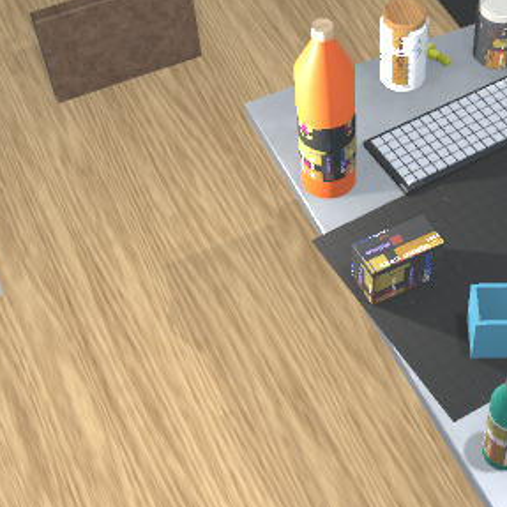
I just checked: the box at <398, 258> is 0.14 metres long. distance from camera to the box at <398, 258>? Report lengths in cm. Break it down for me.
Actual size ≈ 14.0 cm (given)
Endpoints: (354, 278), (441, 240)
Size in pixels = √((441 − 354)² + (278 − 240)²) = 95 px
Focal length ≈ 1150 px
Distance = focal length × actual size / size in pixels = 1150 × 14.0 / 95 = 169.5 cm
